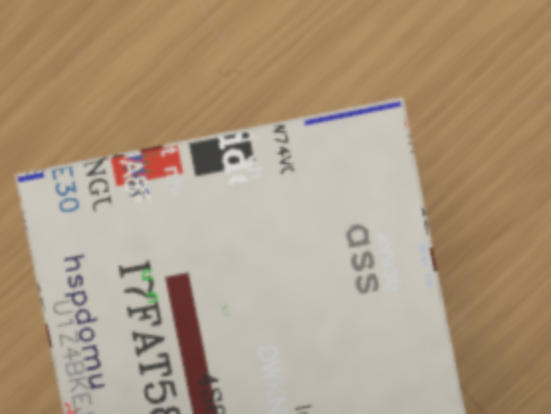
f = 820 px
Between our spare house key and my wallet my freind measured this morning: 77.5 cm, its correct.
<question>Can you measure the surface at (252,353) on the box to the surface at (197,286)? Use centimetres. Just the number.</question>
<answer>1.8</answer>
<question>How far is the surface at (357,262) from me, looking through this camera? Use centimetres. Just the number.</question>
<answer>16.8</answer>
